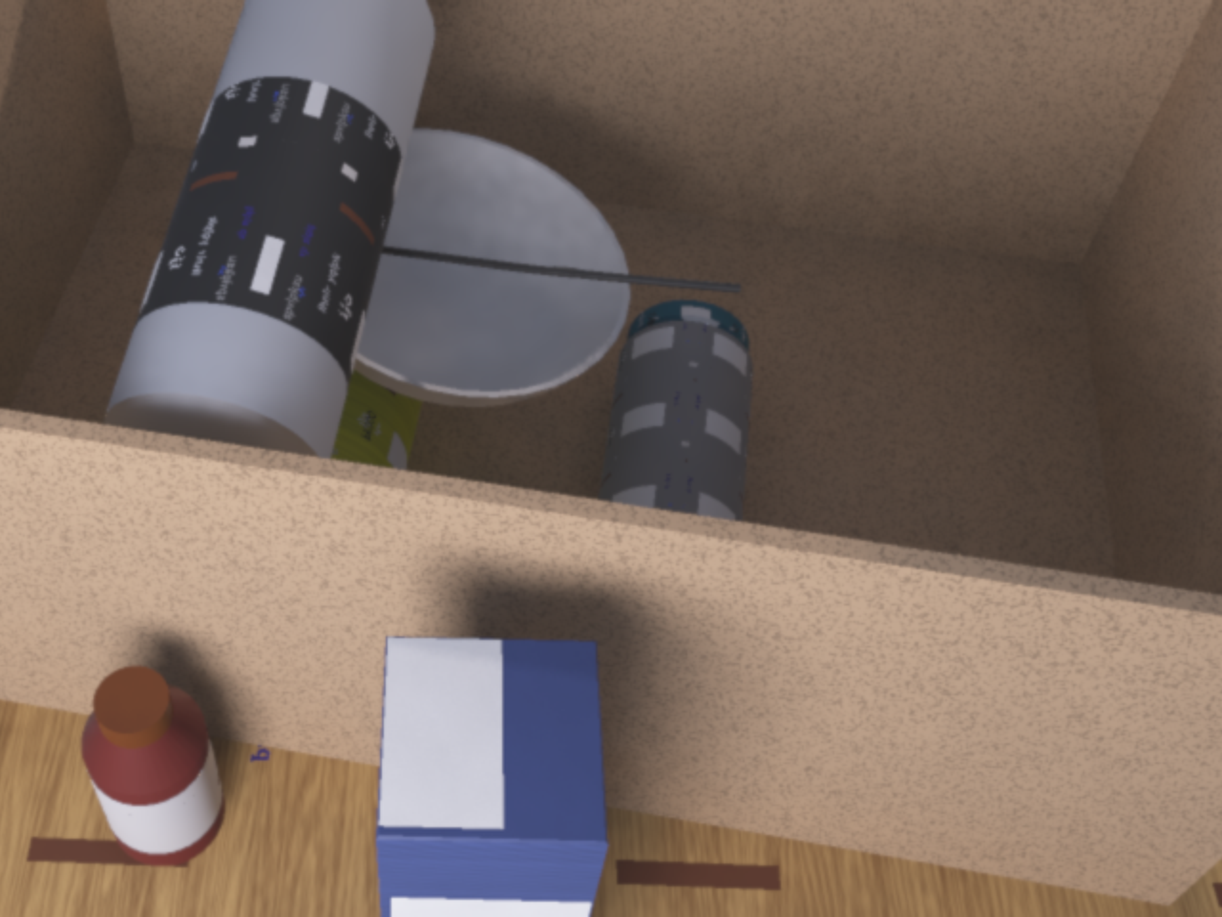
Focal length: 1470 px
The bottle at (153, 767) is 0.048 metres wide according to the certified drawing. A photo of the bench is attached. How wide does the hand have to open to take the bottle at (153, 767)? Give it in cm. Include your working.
Actual size = 4.8 cm (given)
No estimate is needed, so the answer is 4.8 cm.
